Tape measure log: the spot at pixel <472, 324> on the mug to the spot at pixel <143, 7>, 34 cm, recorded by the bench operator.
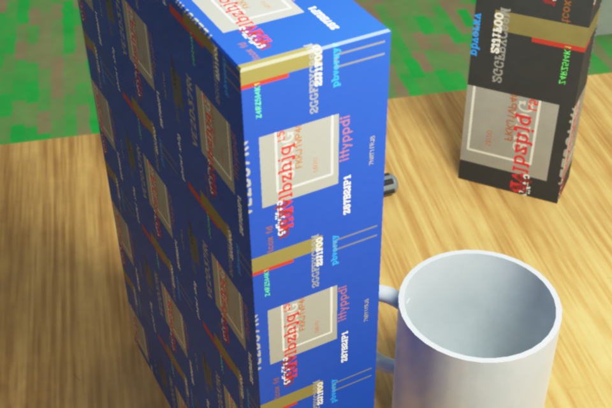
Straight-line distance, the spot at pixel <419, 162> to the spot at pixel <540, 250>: 15 cm.
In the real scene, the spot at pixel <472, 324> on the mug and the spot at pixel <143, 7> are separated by 34 cm, point to point.
